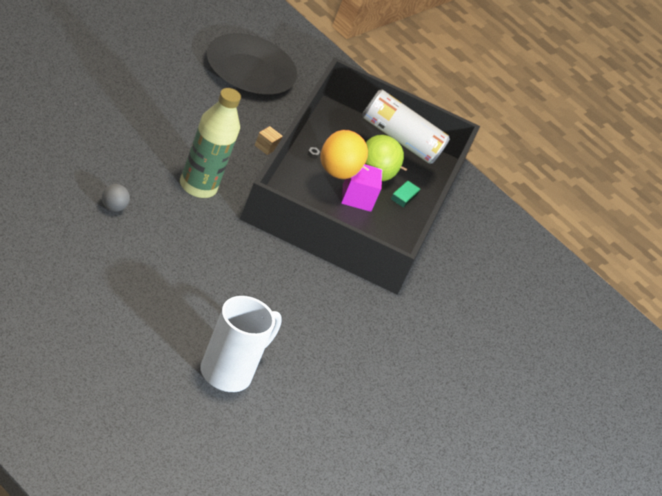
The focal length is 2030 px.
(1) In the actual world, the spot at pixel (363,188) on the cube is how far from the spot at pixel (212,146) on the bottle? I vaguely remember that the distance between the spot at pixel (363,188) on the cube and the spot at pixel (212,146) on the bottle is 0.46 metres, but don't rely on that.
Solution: Somewhere around 0.26 metres.
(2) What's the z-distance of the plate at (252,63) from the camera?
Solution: Somewhere near 3.3 metres.
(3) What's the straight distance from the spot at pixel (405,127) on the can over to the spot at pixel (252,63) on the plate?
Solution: Somewhere around 0.31 metres.
